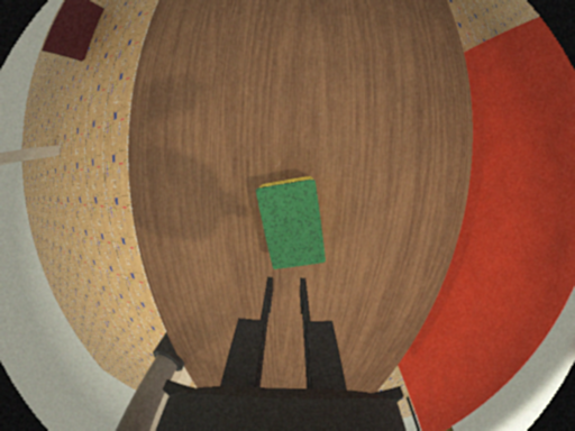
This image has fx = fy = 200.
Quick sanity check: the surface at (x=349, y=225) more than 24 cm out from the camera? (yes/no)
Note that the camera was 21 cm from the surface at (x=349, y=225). No
